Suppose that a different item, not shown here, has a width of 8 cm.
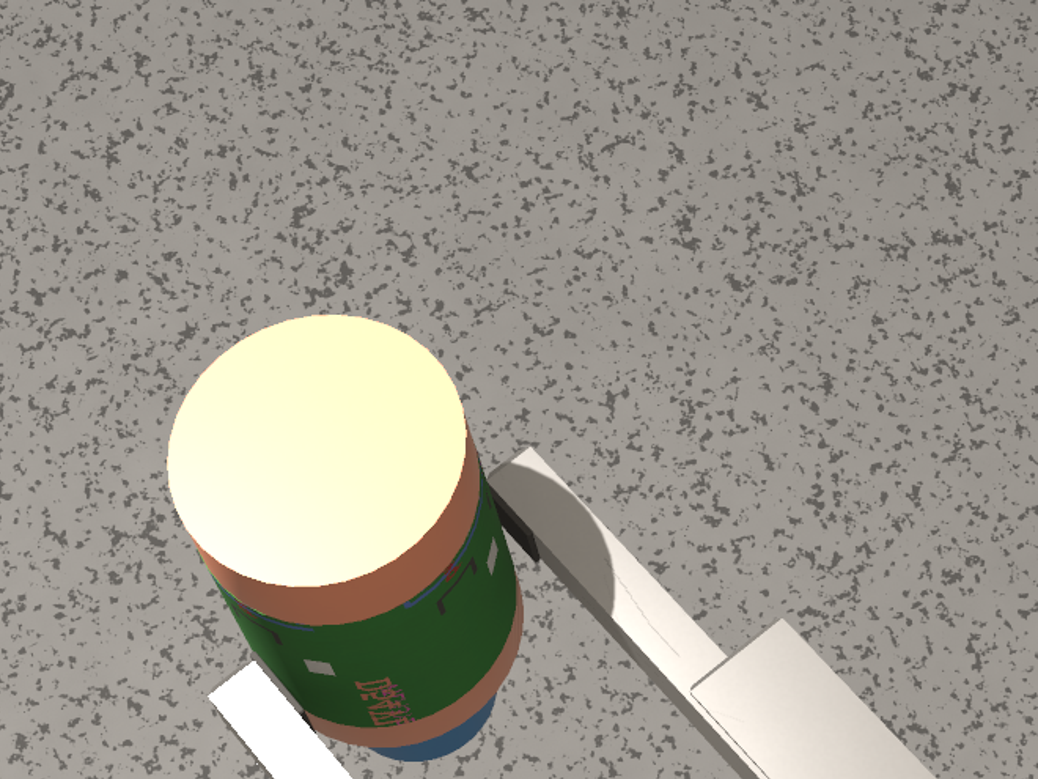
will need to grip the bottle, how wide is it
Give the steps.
Distance ≈ 47.1 cm
Opposite edges: (218, 587), (492, 496)
Apparent size = √((492 − 218)² + (587 − 496)²) = 289 px
Focal length ≈ 2940 px
Actual size = distance × apparent size / focal length = 47.1 × 289 / 2940 = 4.6 cm
